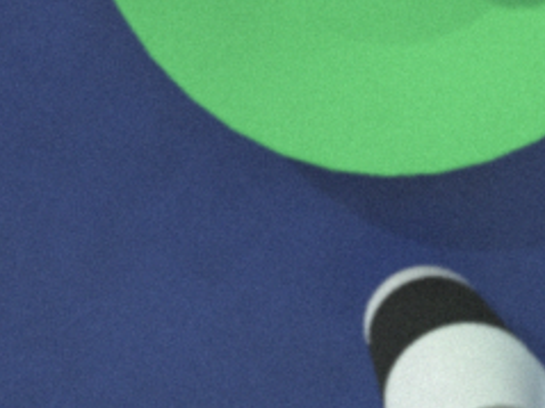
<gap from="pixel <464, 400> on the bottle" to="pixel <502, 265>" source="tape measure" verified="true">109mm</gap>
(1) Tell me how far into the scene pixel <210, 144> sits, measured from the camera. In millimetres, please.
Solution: 270
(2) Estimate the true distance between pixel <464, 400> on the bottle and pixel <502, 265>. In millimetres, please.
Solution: 109
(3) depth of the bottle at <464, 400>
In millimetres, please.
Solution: 175
